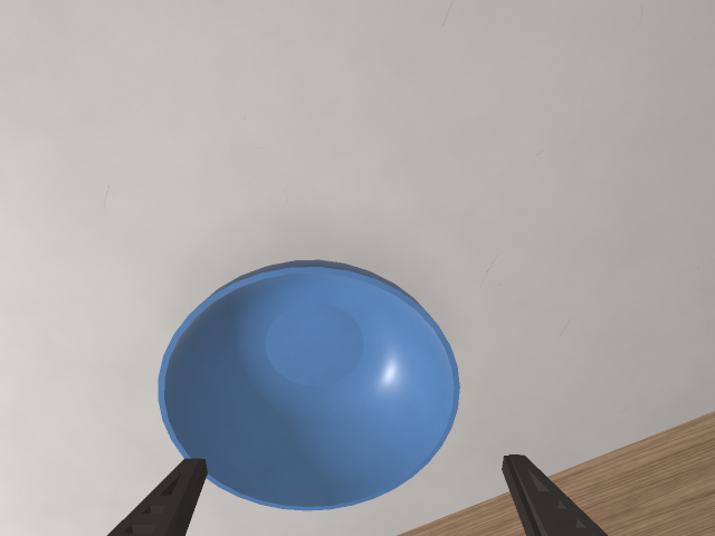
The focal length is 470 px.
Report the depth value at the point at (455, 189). 25.4 cm
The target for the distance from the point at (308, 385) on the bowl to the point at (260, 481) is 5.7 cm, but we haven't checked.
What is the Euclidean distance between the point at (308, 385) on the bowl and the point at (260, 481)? 6 cm
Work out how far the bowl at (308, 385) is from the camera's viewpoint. 29.5 cm
